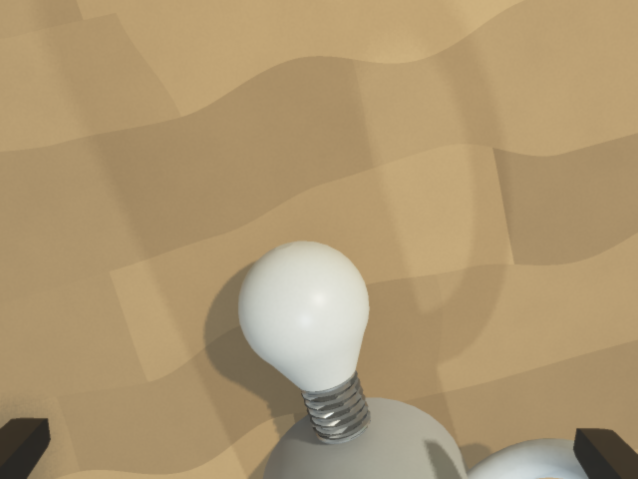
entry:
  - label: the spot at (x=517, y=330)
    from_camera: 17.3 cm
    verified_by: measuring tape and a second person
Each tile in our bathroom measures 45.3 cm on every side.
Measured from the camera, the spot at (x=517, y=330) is 17.3 cm away.
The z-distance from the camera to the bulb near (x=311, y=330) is 13.3 cm.
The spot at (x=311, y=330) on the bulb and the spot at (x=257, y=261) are 2.5 cm apart.
